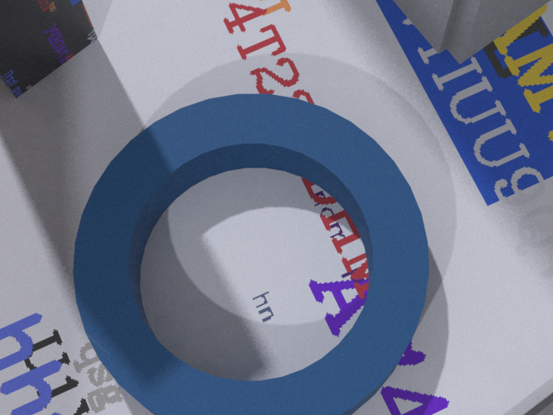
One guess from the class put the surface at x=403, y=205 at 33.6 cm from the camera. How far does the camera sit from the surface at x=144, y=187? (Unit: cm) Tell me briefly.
Maybe 34.3 cm.
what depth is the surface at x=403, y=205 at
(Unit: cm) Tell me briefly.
Maybe 33.9 cm.
